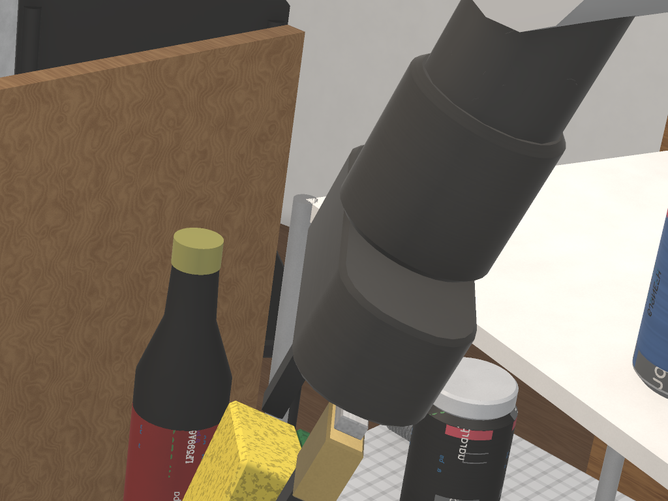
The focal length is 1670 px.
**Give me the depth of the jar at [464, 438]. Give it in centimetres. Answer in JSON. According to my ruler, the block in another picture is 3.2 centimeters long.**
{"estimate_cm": 111.4}

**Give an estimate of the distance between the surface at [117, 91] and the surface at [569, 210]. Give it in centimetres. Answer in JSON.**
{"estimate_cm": 46.1}

